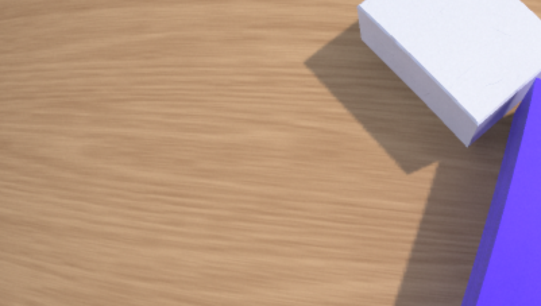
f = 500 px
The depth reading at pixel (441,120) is 22.3 centimetres.
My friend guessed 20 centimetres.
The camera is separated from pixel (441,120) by 22.3 centimetres.
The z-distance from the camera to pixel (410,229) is 21.2 centimetres.
